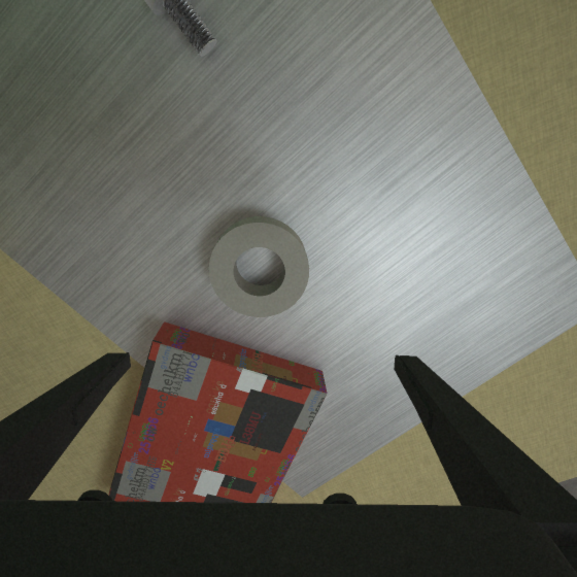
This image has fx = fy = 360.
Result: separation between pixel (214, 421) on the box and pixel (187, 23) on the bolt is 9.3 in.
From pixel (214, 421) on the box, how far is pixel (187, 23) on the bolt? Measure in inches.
9.3 in

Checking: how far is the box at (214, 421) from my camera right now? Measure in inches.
around 10 in

